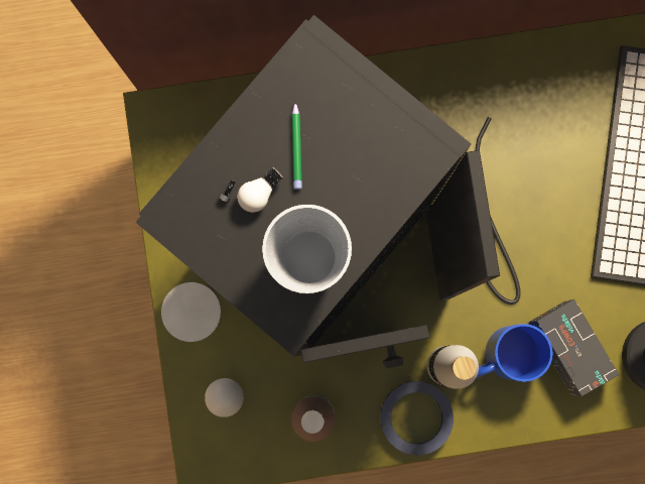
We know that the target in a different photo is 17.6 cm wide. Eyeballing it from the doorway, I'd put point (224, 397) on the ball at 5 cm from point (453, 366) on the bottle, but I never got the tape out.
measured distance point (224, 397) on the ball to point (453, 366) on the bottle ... 36.1 cm
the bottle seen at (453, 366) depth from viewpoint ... 146.2 cm
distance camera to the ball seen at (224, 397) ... 163.3 cm
